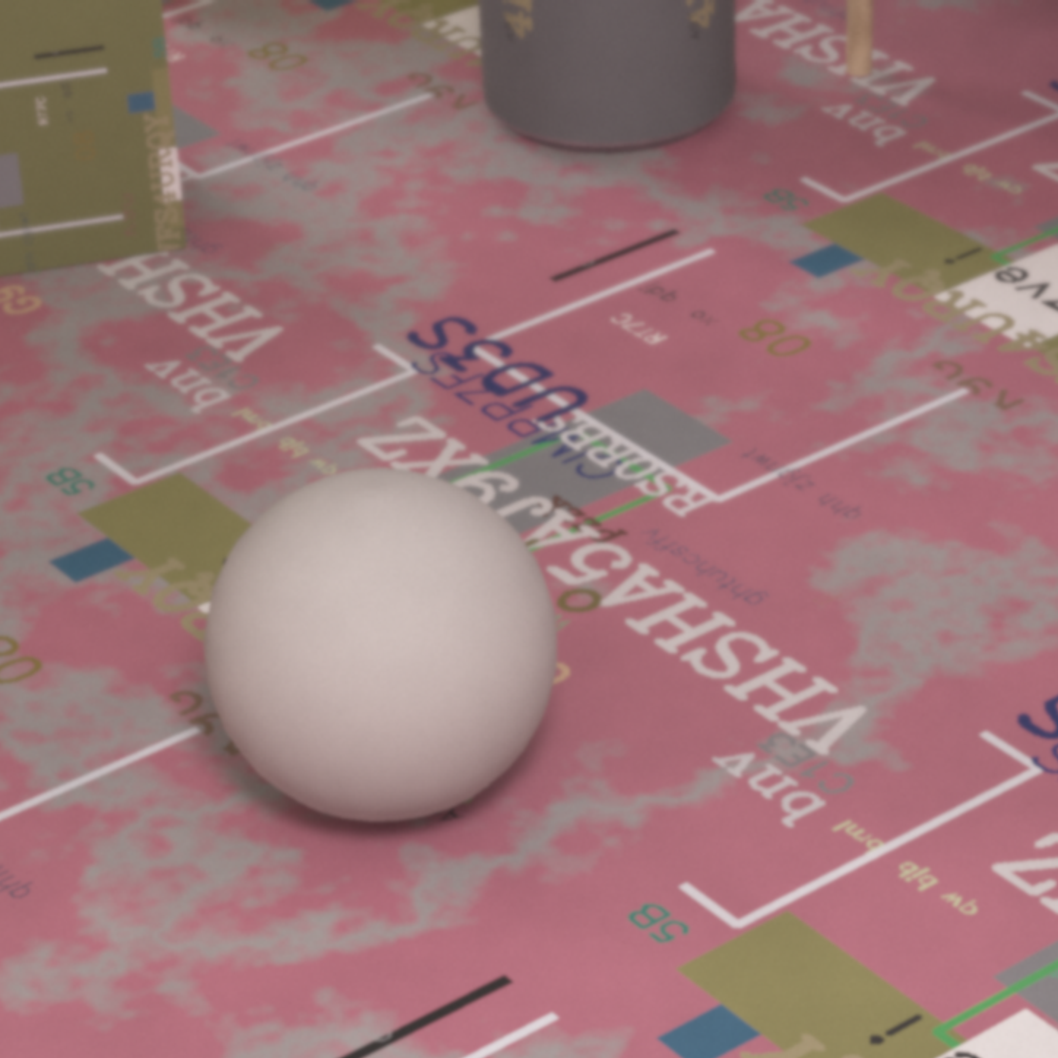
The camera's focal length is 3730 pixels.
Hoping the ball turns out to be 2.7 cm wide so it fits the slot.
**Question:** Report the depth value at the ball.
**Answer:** roughly 67.2 cm

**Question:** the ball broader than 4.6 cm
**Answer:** yes

